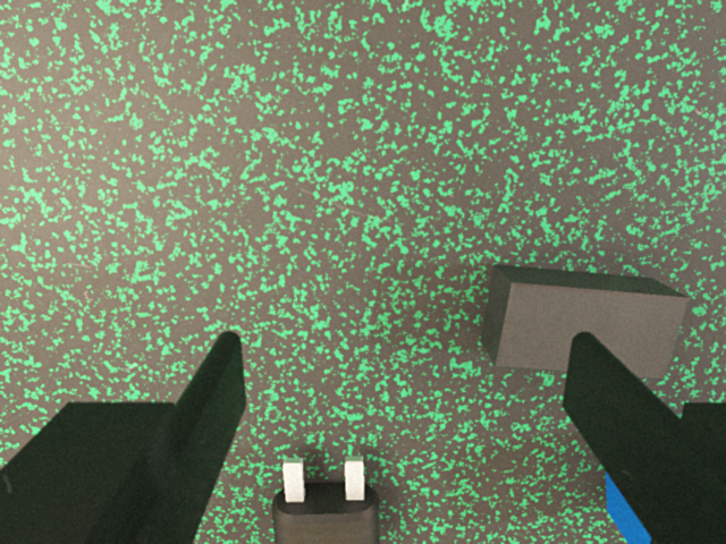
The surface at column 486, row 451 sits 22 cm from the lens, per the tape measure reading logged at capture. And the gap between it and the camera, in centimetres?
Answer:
22 cm
